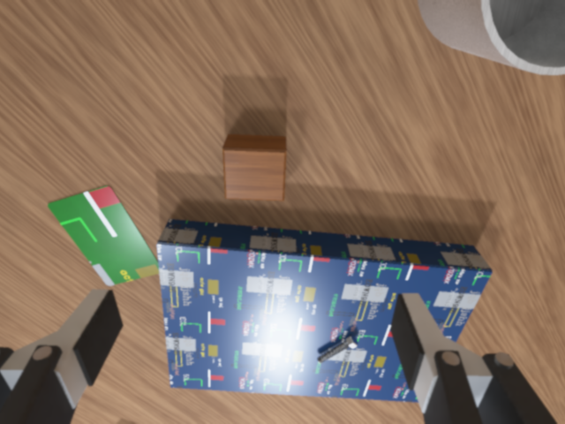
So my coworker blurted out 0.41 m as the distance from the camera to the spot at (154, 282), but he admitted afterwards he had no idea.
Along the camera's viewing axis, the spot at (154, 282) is 0.312 m out.
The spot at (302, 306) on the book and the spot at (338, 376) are 0.095 m apart.
